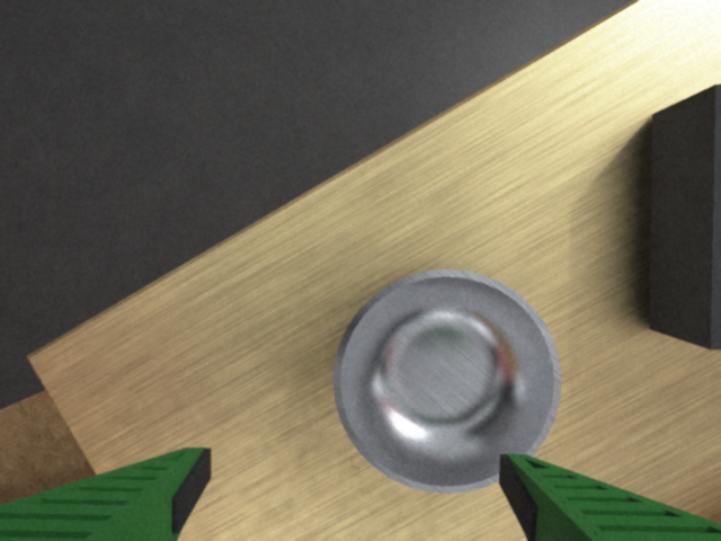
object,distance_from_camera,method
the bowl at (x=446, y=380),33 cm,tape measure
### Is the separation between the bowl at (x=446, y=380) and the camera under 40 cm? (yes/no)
Yes.

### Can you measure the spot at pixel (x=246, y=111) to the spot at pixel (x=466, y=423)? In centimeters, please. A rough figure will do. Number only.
102

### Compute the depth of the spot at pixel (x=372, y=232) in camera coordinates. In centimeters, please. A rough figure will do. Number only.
33

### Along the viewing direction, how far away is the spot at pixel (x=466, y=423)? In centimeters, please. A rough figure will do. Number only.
33

